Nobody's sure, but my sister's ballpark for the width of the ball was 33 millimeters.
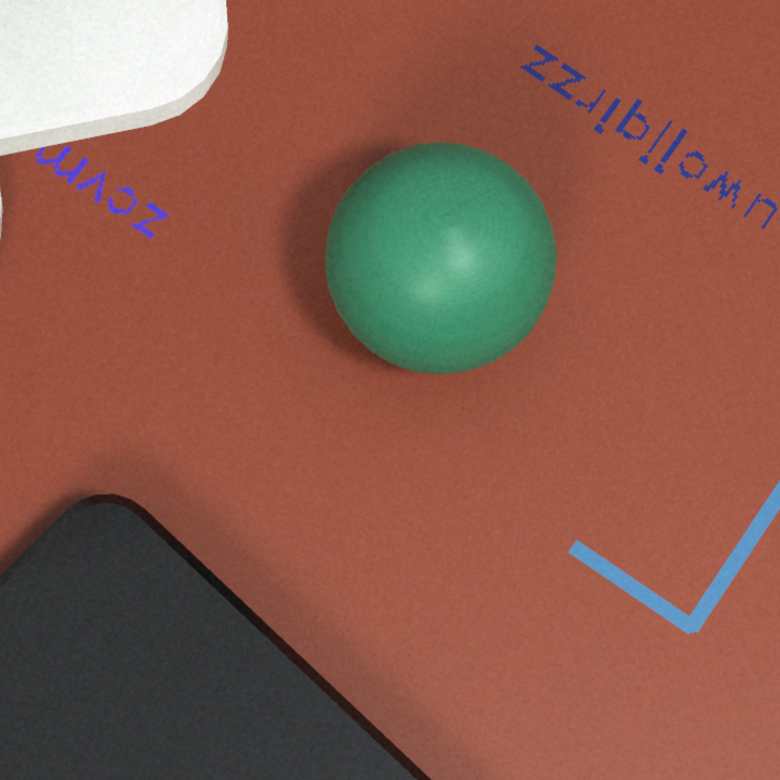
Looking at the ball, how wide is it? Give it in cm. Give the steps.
Distance ~ 47.0 cm
Edges: (359, 339), (522, 177)
Span in pixels = sqrt((522 - 359)**2 + (339 - 177)**2) = 230 px
Focal length ~ 2780 px
Actual span = distance * span in pixels / focal length = 47.0 * 230 / 2780 = 3.9 cm
